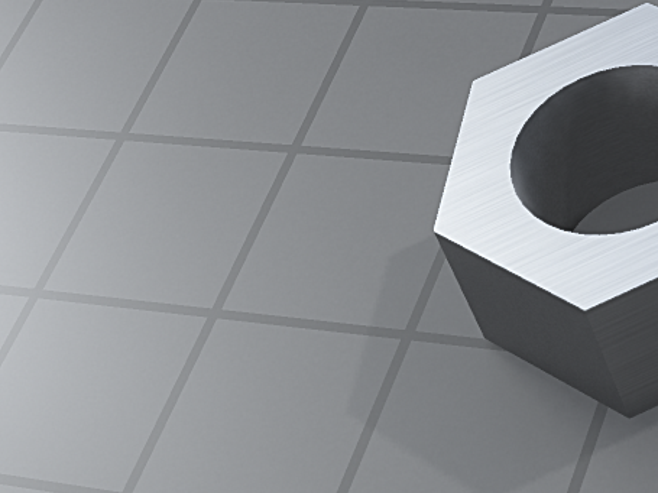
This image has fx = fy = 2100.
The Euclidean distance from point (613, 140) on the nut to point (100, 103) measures 8.2 centimeters.
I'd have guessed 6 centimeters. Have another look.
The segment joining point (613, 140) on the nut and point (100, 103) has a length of 8.2 centimeters.
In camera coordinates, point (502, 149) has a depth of 23.4 centimeters.
